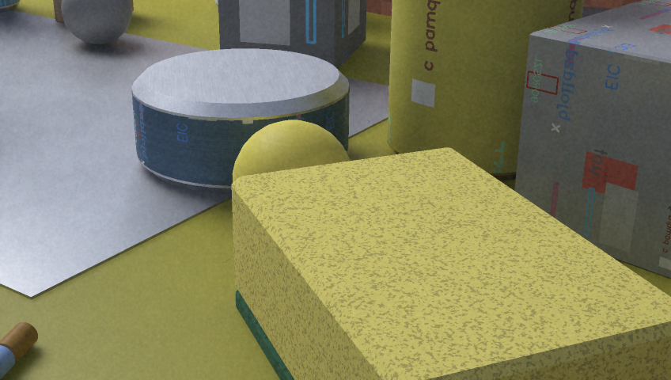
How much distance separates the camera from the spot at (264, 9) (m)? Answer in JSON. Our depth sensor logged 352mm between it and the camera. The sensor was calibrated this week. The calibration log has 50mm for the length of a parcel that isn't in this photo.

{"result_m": 0.352}

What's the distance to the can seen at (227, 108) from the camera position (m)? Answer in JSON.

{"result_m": 0.238}

